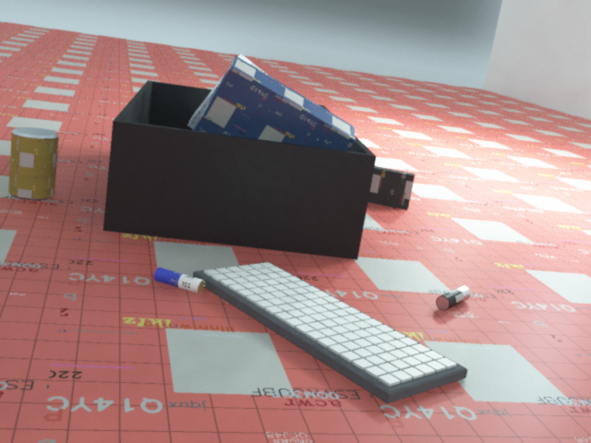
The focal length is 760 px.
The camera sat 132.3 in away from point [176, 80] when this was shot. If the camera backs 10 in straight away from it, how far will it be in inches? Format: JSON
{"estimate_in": 142.3}
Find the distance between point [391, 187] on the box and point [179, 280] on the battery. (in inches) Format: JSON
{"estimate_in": 29}
